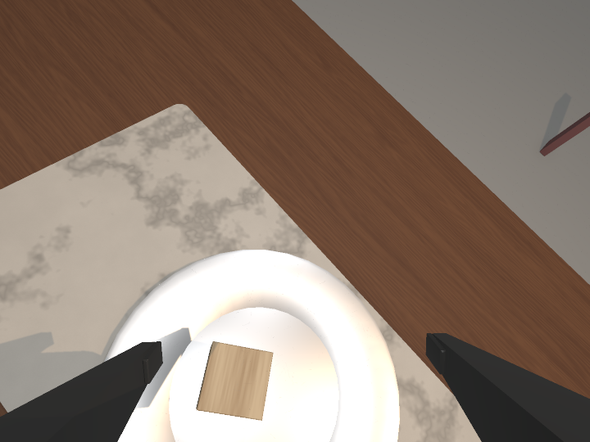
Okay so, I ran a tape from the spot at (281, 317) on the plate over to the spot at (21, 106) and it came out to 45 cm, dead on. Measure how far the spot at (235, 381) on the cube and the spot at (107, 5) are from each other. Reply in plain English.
I get 62.4 cm.

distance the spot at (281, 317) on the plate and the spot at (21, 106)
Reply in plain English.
45 cm

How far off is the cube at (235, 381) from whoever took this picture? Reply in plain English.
36.5 cm from the camera.

